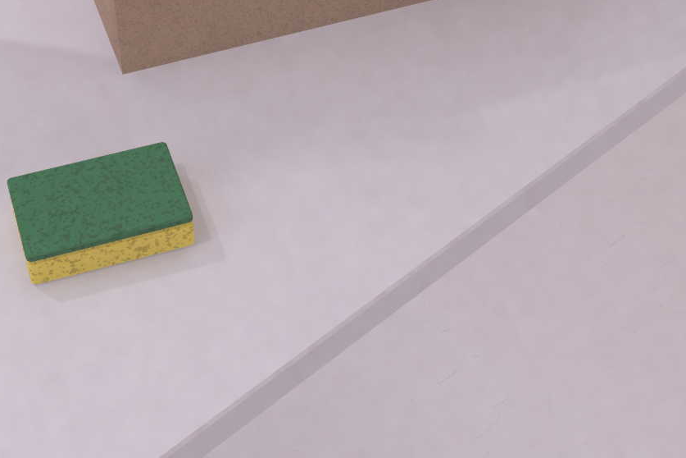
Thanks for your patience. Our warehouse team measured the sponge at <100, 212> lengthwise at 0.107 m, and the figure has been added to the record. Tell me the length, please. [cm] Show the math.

Physical size = 10.7 cm (from the question)
So the length is 10.7 cm.
